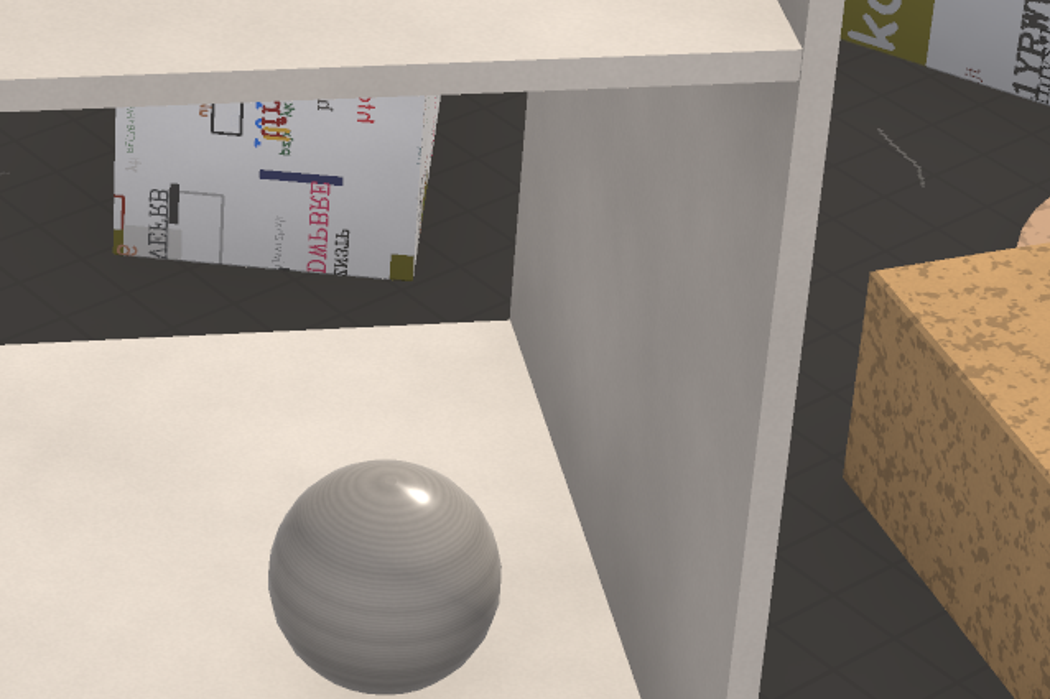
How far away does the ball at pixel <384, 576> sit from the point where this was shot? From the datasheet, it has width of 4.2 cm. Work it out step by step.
Physical size = 4.2 cm (as stated)
Opposite edges: (289, 640), (481, 513)
Size in the image = √((481 − 289)² + (640 − 513)²) = 230 px
Focal length ≈ 3890 px
Depth = focal length × physical size ÷ size in the image = 3890 × 4.2 ÷ 230 = 71.0 cm
